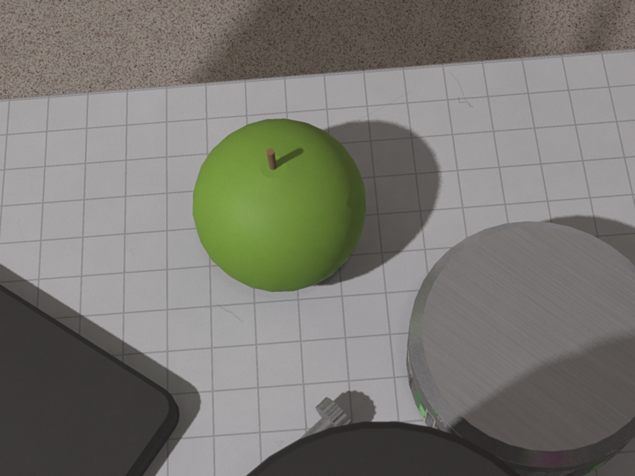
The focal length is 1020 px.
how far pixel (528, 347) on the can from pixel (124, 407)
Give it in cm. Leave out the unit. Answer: 13.8
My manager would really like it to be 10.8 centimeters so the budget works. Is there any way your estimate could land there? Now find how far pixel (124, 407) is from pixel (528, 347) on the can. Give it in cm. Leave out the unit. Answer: 13.8
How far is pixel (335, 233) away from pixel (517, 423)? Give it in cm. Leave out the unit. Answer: 8.5
